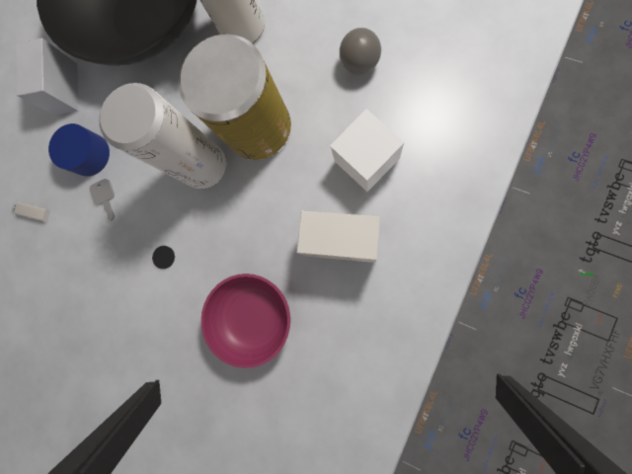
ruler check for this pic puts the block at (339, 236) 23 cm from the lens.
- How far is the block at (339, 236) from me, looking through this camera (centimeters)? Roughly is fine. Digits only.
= 23
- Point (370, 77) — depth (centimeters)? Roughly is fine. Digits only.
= 28
